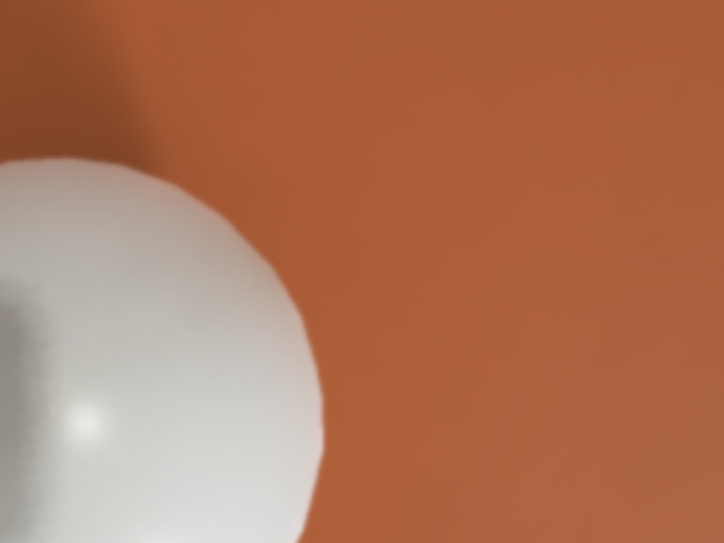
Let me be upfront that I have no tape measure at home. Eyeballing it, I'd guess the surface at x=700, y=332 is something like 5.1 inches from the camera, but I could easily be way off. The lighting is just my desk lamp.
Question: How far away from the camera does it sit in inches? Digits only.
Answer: 7.5

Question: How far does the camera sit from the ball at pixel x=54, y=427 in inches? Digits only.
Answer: 4.5

